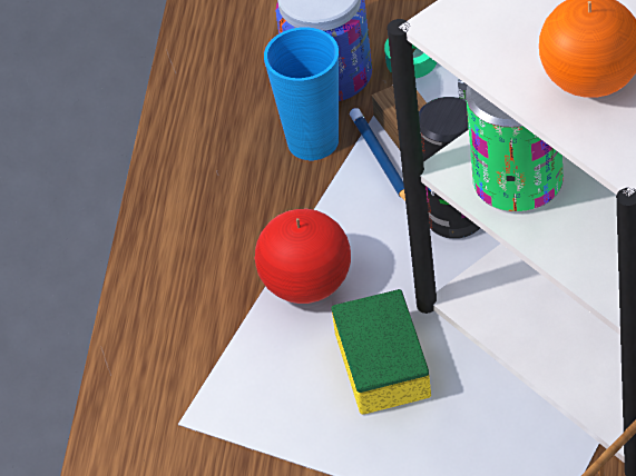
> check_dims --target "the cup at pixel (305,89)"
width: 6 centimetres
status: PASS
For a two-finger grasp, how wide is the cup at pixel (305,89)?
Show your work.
True size = 6.0 cm (your figure)
So the width is 6.0 cm.
